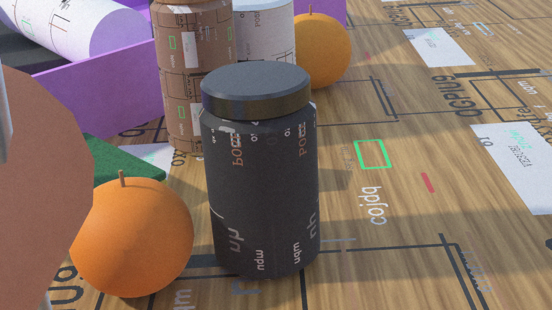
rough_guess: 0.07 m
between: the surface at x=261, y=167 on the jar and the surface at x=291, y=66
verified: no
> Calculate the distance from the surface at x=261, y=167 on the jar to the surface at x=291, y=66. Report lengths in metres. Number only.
0.065
